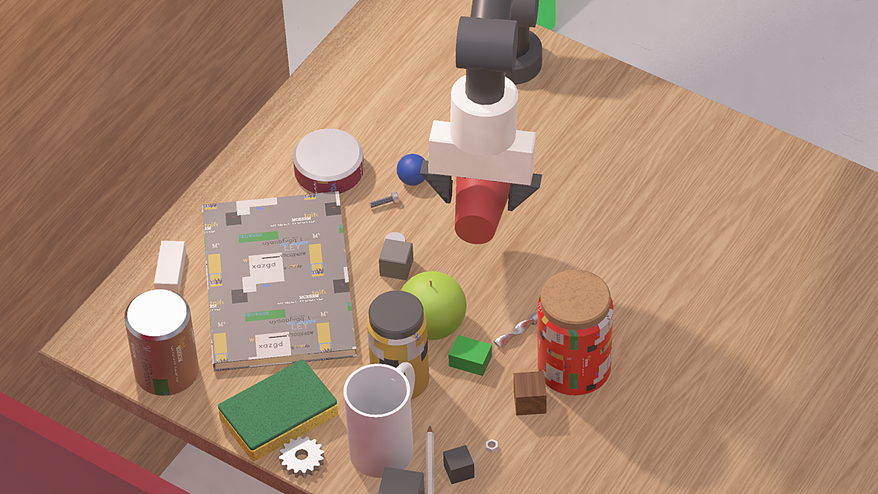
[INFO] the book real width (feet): 0.5
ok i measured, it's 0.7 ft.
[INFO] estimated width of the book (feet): 0.7
